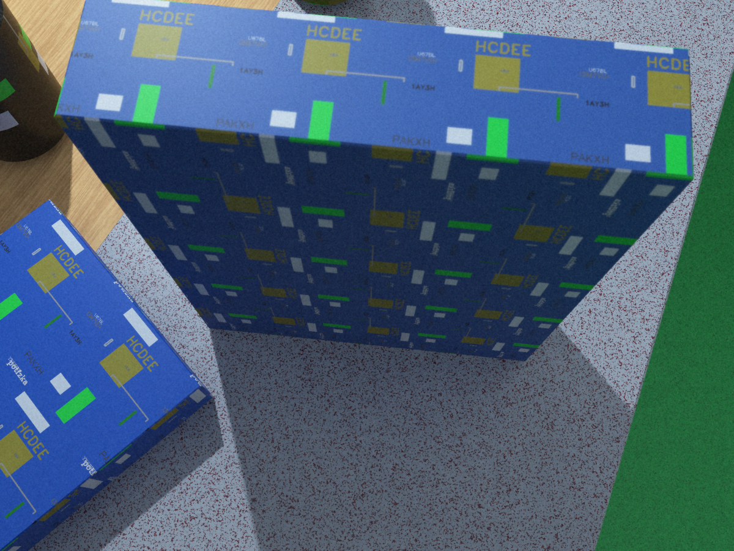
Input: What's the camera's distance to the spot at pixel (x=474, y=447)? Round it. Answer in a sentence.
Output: Seen from the camera, the spot at pixel (x=474, y=447) lies at a depth of 51cm.
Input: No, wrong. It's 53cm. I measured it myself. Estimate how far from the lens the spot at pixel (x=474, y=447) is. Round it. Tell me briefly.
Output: The spot at pixel (x=474, y=447) sits 53cm from the camera.
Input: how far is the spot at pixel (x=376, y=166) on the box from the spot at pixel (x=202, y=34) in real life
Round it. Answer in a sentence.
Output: Taking depth into account, the spot at pixel (x=376, y=166) on the box and the spot at pixel (x=202, y=34) are 8cm apart.
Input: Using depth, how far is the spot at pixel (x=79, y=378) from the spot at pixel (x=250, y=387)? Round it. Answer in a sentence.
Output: The distance from the spot at pixel (x=79, y=378) to the spot at pixel (x=250, y=387) is 11cm.
